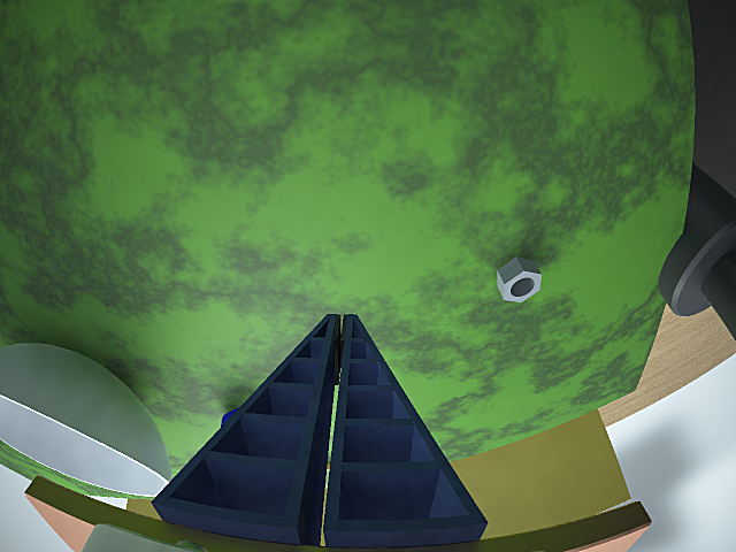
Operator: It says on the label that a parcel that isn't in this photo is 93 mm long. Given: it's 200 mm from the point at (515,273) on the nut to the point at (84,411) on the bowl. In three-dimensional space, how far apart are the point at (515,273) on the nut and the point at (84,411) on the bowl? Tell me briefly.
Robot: I get 200 mm.
